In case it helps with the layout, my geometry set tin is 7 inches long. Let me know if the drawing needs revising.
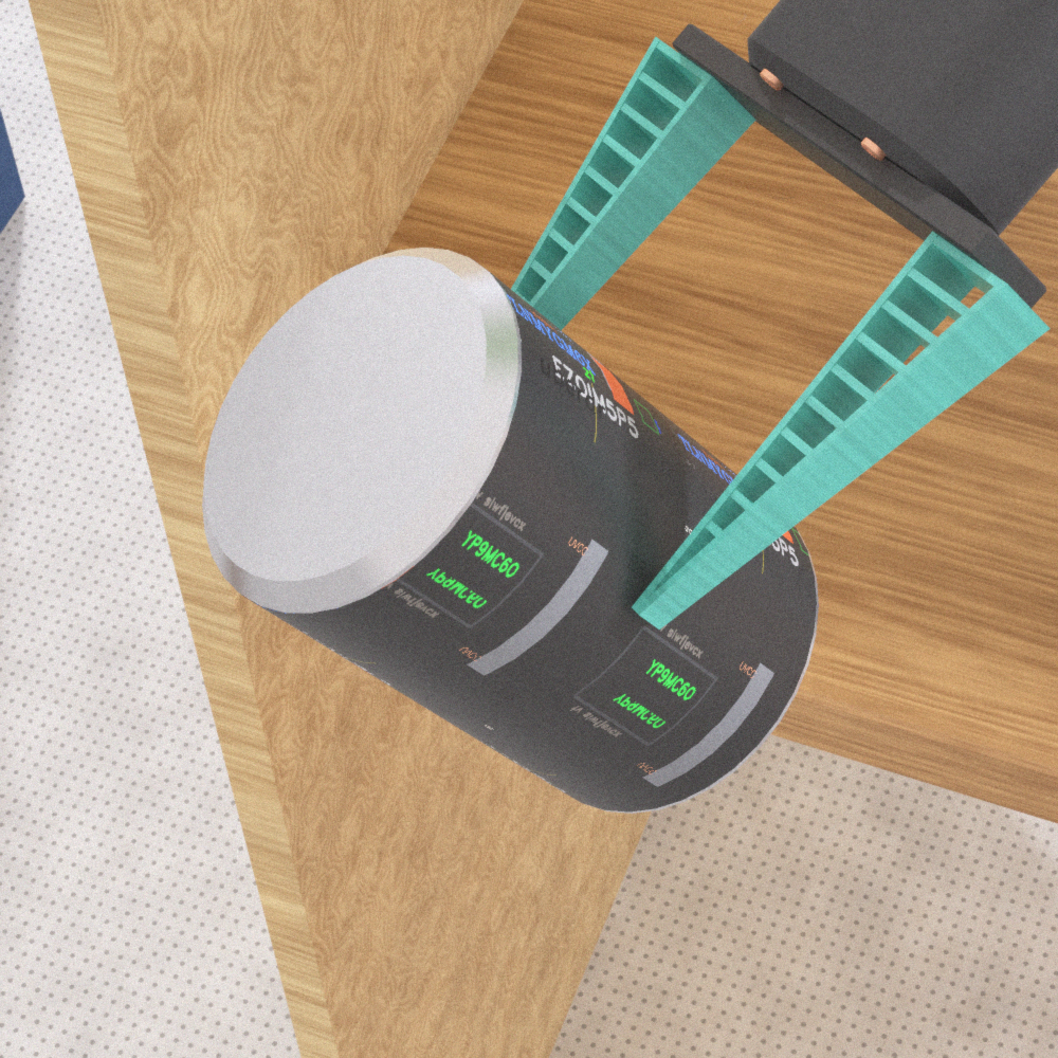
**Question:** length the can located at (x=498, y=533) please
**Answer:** 5 inches.

